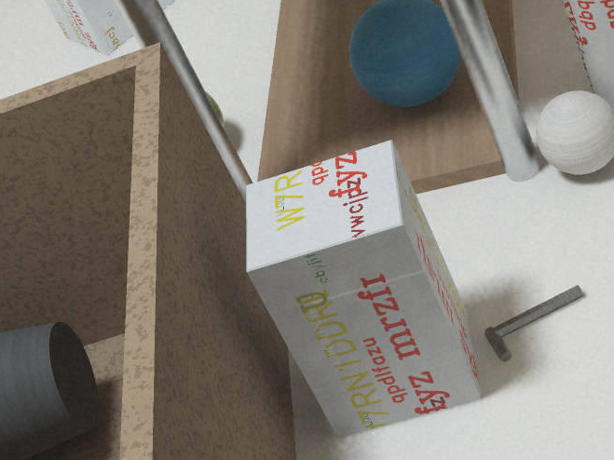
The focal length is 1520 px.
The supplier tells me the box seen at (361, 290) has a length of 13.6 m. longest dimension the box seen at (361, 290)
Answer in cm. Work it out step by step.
13.6 m can't be right, so I'll go by the picture.
Distance from the camera ≈ 73.2 cm
Opposite edges: (302, 168), (411, 417)
Span in pixels = √((411 − 302)² + (417 − 168)²) = 272 px
Physical span = distance from the camera × span in pixels / focal length = 73.2 × 272 / 1520 = 13.1 cm
